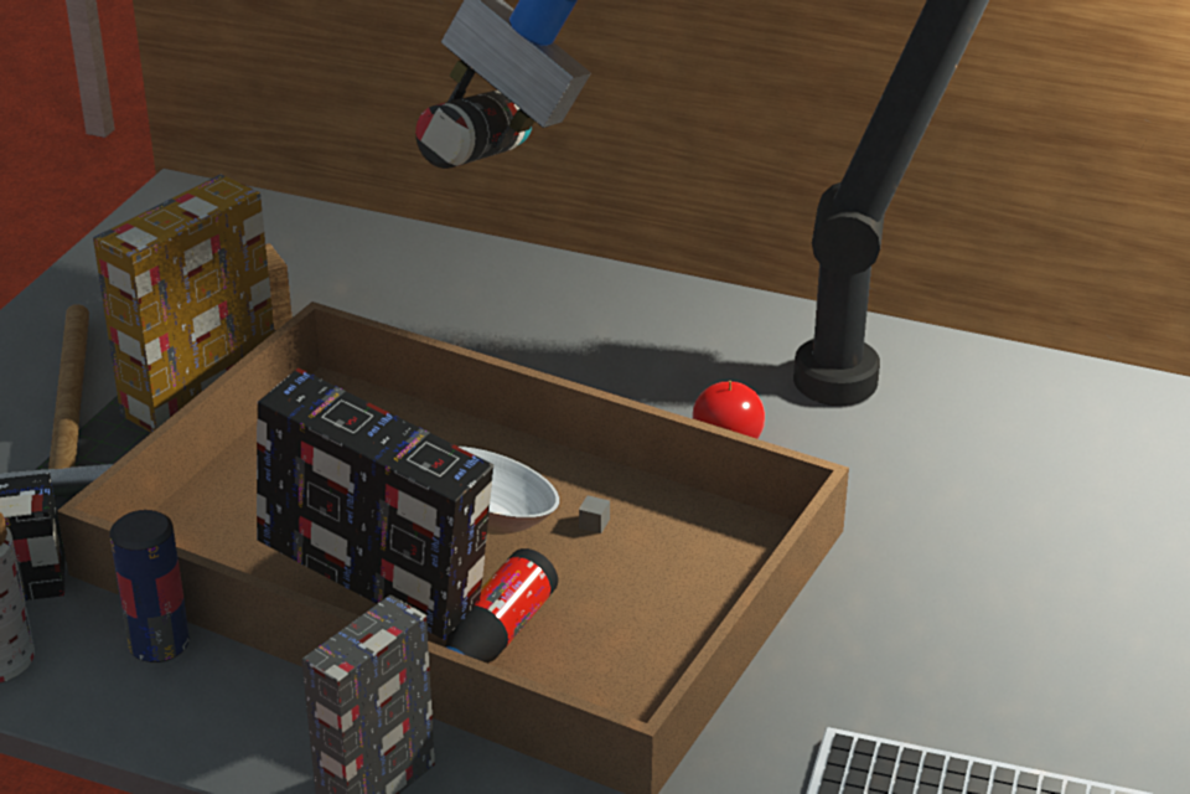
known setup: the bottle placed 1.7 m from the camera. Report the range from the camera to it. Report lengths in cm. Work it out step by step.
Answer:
Distance from the camera = 170.0 cm (given)
So the depth is 170.0 cm.
